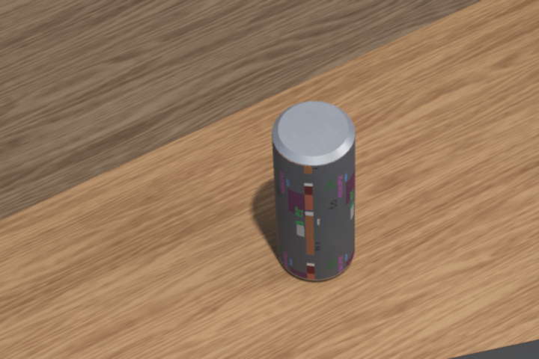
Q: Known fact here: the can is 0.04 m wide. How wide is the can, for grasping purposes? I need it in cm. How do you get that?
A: Real span = 4.0 cm (given)
Answer: 4.0 cm
